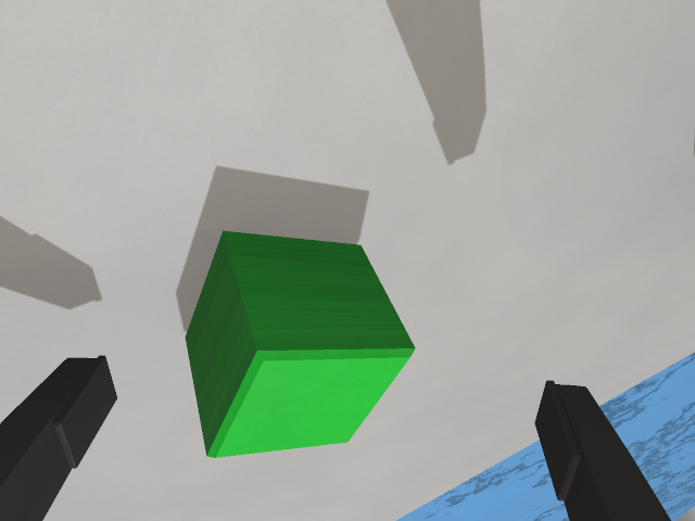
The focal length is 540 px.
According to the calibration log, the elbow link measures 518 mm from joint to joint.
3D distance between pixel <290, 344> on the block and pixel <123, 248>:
47 mm
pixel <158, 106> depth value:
104 mm
